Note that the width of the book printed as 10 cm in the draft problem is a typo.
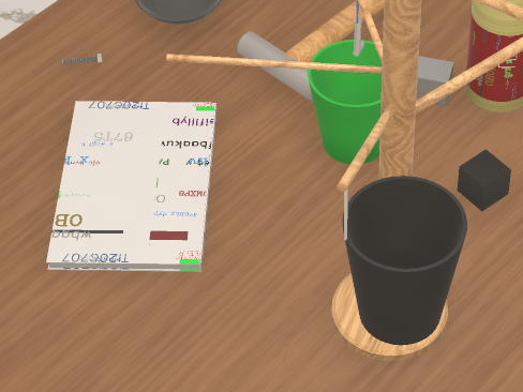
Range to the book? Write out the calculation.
Real size ~ 14.1 cm
Endpoints: (61, 179), (208, 193)
Size in pixels = sqrt((208 - 61)**2 + (193 - 179)**2) = 148 px
Focal length ~ 1560 px
Distance = focal length * real size / size in pixels = 1560 * 14.1 / 148 = 148.6 cm
